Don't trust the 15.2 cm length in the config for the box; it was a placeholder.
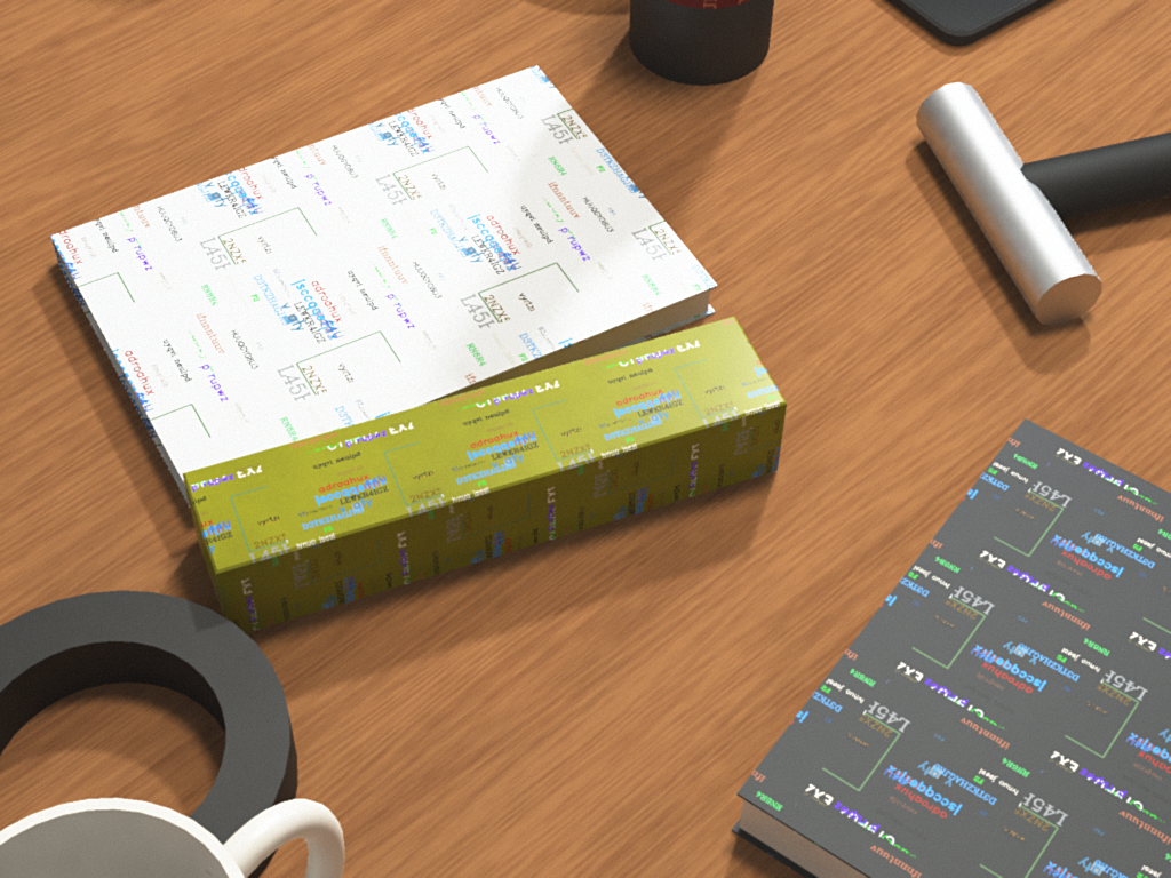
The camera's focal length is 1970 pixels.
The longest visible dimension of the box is 19.8 cm.
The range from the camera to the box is 64.2 cm.
